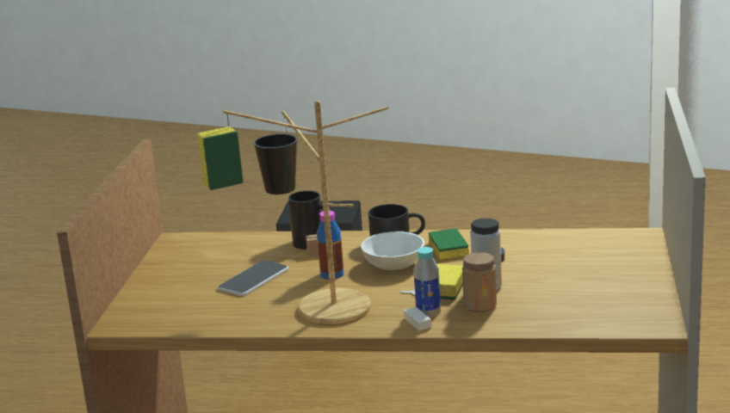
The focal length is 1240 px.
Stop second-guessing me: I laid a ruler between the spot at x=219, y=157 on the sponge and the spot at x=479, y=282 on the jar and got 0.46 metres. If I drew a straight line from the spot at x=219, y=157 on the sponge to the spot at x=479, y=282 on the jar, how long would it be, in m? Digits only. 0.46
